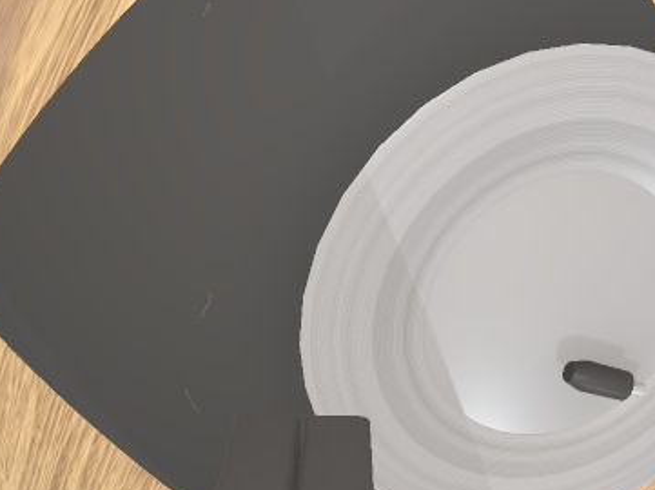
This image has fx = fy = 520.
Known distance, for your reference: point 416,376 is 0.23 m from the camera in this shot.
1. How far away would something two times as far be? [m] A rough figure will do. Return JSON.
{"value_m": 0.46}
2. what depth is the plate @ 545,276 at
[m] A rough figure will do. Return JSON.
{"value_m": 0.21}
